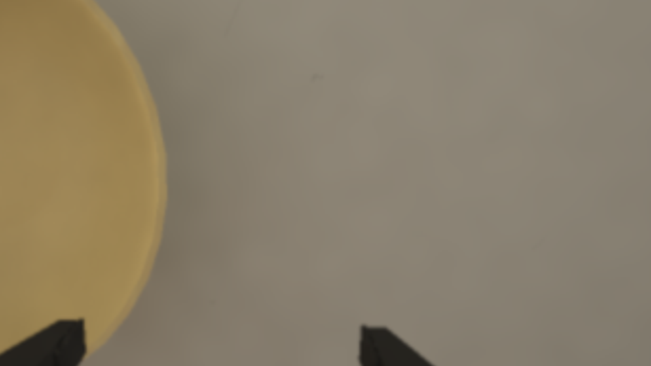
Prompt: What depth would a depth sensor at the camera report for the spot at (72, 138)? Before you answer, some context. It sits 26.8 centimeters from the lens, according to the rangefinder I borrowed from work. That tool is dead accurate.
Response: 26.8 centimeters

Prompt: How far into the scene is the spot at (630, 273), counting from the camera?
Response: 32.4 centimeters

